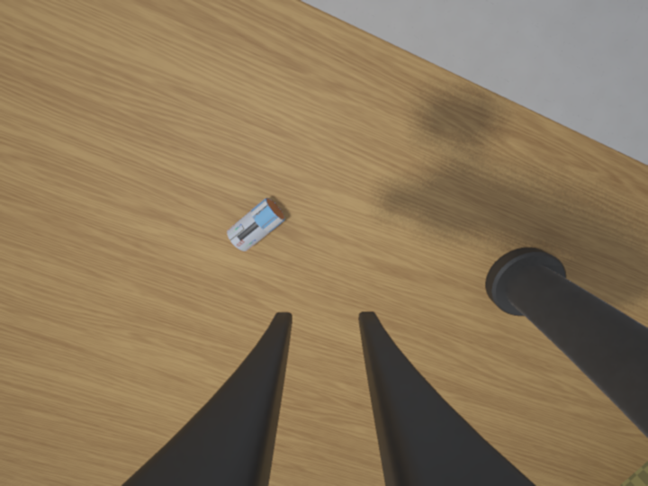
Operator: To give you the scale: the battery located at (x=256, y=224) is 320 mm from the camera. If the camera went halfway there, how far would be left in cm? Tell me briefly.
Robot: That would be 16 centimeters.
